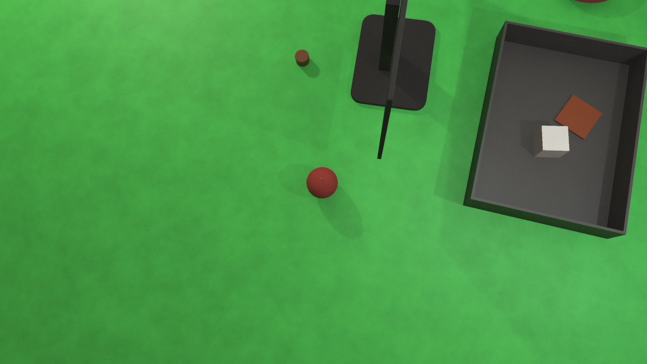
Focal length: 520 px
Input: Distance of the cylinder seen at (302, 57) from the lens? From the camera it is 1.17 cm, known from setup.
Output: It looks closer to 1.17 m, so I'd double-check that 1.17 cm.
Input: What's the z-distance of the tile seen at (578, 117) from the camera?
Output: 1.12 m
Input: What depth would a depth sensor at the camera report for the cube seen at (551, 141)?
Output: 1.063 m
